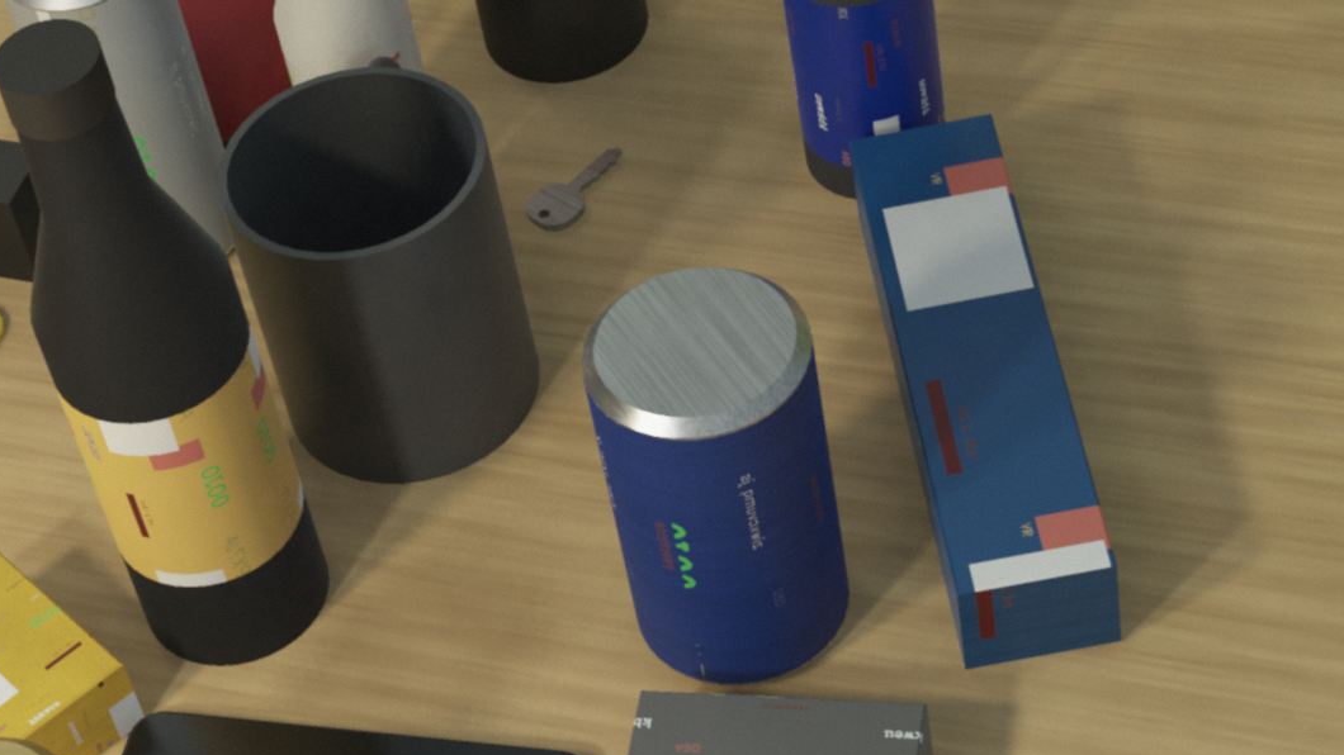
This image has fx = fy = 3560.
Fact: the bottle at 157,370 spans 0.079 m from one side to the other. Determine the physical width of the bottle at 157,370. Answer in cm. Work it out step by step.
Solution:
Real span: about 7.9 cm (given)
No estimate is needed, so the answer is 7.9 cm.
